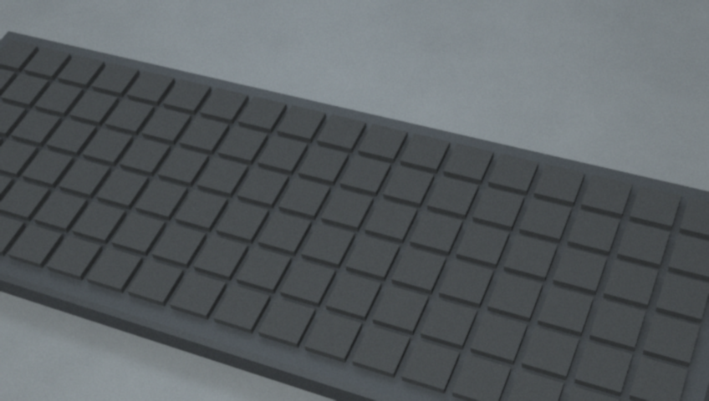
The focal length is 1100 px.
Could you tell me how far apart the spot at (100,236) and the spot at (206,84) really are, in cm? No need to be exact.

approximately 9 centimeters

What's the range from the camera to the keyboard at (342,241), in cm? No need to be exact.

approximately 43 centimeters

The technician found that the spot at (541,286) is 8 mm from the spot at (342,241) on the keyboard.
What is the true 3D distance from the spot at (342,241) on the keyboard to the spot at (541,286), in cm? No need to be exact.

Roughly 8 centimeters. The 8 mm figure must have the wrong number or unit.

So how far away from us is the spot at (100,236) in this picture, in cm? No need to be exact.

approximately 45 centimeters

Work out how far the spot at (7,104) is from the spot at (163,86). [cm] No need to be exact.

approximately 7 centimeters

